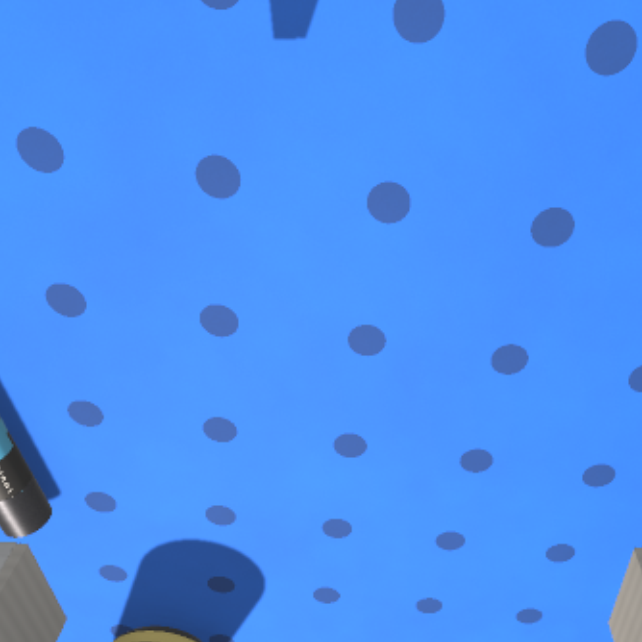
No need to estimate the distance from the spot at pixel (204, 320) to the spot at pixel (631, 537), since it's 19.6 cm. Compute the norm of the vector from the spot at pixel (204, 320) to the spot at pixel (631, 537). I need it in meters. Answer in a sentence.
The vector from the spot at pixel (204, 320) to the spot at pixel (631, 537) has a length of 0.196 m.
